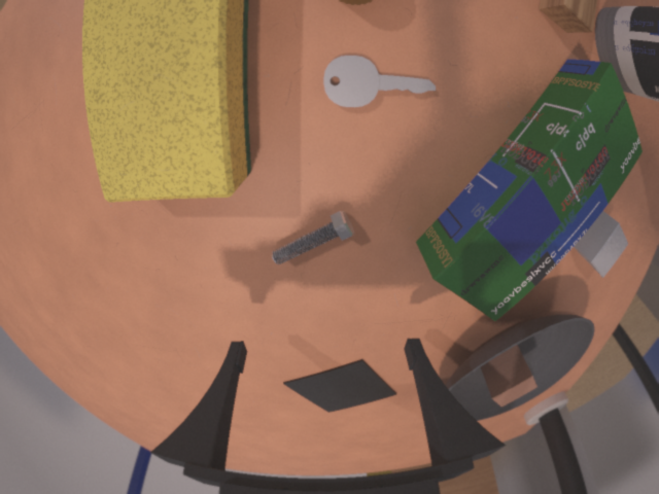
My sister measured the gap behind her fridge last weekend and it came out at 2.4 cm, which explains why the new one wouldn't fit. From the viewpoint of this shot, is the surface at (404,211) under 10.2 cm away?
no
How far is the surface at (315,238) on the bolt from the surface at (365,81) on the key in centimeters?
My estimate is 7.2 cm.
